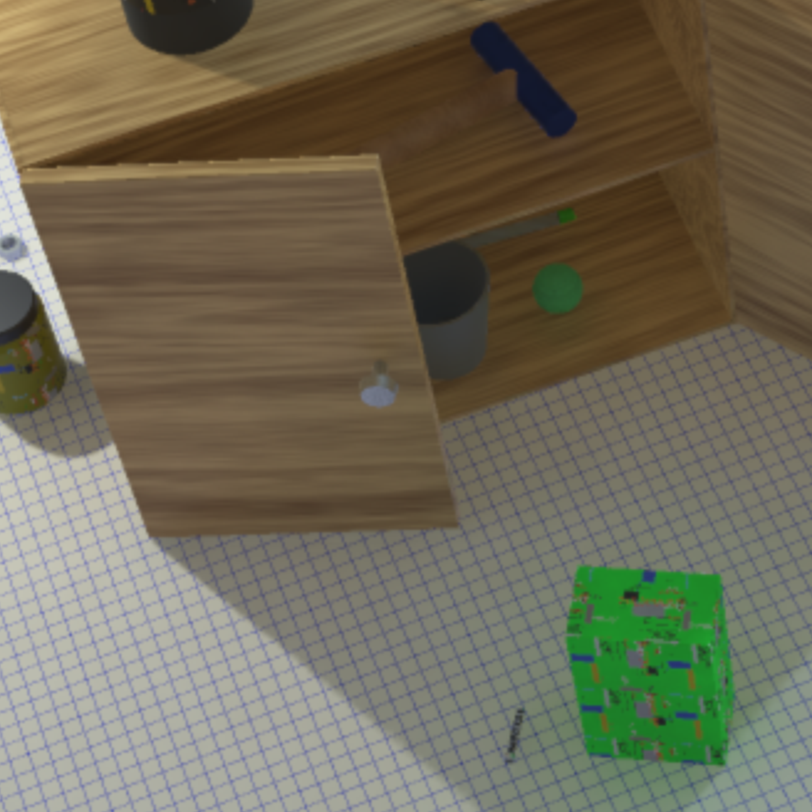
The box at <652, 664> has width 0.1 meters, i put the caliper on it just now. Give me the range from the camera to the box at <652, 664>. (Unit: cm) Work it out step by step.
Real span ≈ 10.0 cm (as stated)
Endpoints: (571, 660), (731, 671)
Span in the image = sqrt((731 - 571)^2 + (671 - 660)^2) = 160 px
Focal length ≈ 3230 px
Depth = focal length * real span / span in the image = 3230 * 10.0 / 160 = 201.9 cm
